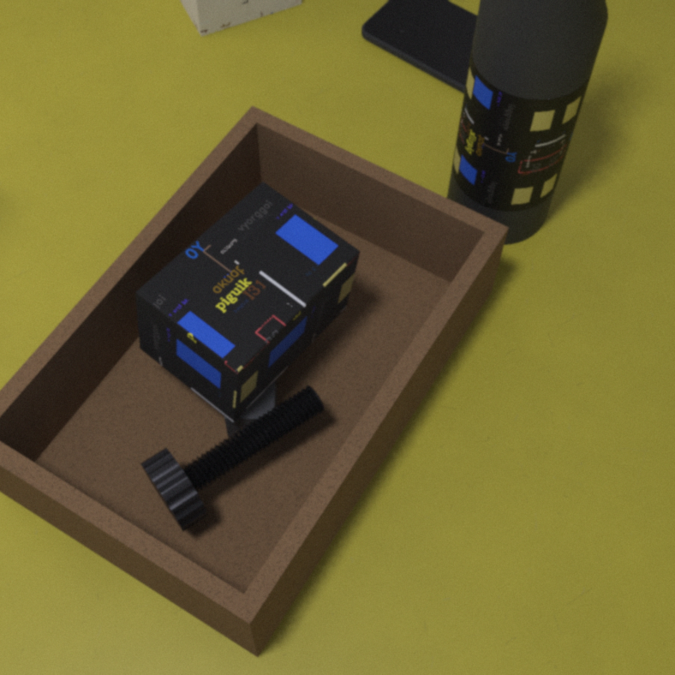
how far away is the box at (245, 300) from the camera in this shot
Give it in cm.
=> 58.8 cm
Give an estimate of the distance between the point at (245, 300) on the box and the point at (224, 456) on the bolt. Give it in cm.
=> 9.6 cm
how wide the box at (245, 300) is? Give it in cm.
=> 13 cm
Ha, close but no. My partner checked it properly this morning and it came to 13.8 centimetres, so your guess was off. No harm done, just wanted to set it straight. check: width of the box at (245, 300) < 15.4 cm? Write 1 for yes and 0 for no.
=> 1
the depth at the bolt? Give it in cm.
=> 64 cm
